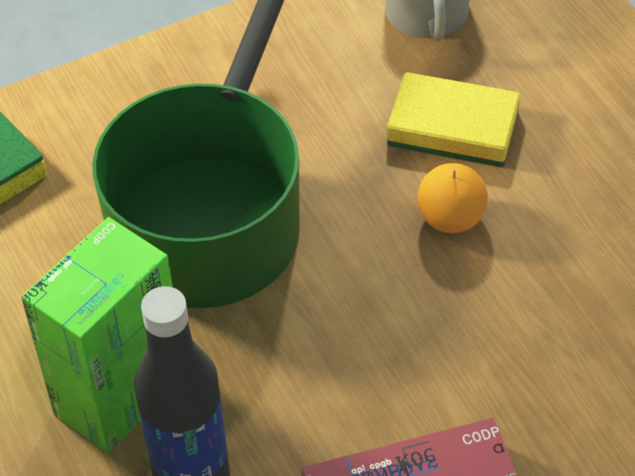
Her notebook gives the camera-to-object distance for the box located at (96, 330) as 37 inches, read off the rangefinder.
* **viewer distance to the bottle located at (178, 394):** 36 inches.
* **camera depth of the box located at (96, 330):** 37 inches.
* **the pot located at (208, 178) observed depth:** 46 inches.
